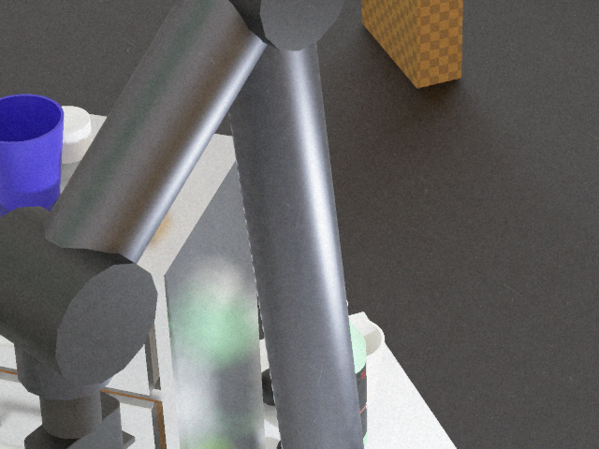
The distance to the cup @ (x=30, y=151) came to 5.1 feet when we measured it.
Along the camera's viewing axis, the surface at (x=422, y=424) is 6.3 feet out.
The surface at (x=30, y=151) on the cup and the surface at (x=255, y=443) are 1.4 feet apart.
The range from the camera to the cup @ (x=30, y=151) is 5.1 feet.
